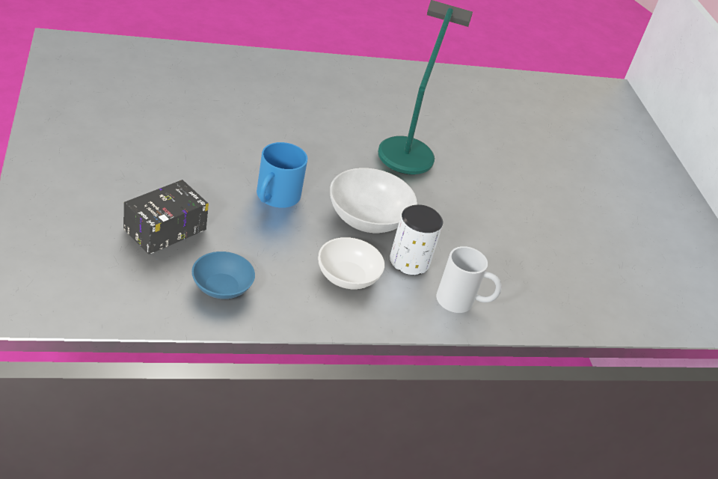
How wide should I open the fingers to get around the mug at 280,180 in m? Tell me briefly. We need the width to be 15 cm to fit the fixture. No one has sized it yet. Something like 0.08m.
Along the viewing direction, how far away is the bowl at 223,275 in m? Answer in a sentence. It's 1.54m away.
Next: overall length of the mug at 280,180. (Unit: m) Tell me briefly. Around 0.12m, longest side.
